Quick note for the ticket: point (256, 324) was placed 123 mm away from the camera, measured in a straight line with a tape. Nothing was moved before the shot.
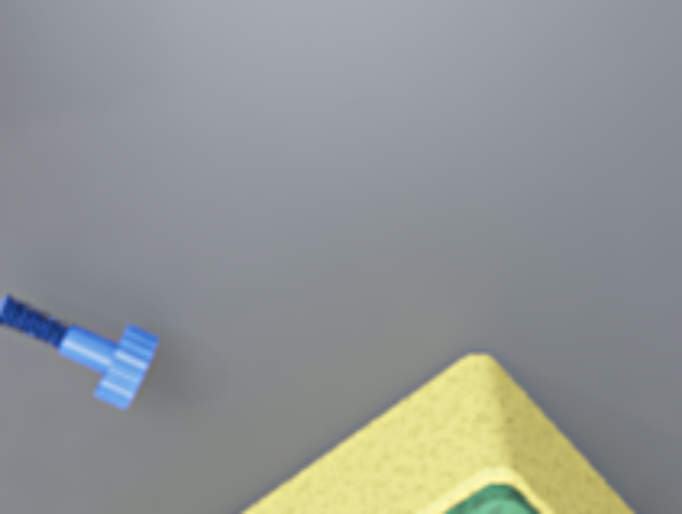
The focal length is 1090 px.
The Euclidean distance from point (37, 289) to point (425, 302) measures 44 mm.
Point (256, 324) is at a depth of 123 mm.
